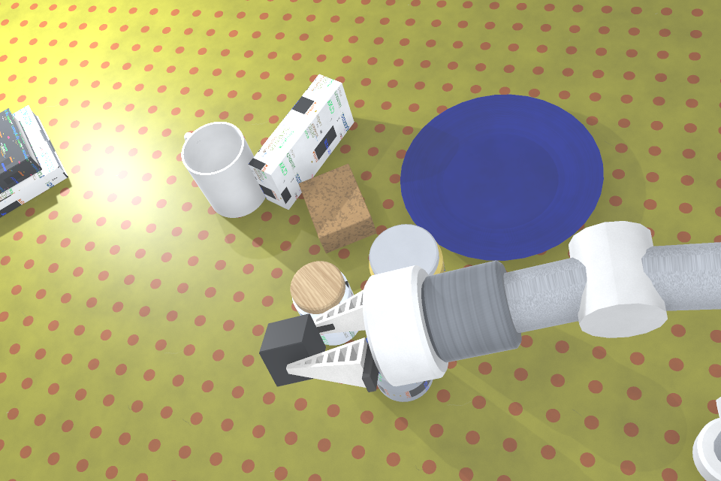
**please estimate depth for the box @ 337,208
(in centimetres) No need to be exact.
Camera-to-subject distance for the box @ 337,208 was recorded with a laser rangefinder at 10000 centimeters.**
About 101 centimeters, going by the photo. Is 10000 centimeters a typo?

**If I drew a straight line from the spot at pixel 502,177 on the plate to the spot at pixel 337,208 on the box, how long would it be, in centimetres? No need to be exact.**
Roughly 23 centimeters

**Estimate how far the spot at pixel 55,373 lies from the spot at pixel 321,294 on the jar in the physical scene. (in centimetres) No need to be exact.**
Roughly 40 centimeters

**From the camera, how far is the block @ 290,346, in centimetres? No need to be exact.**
Roughly 54 centimeters

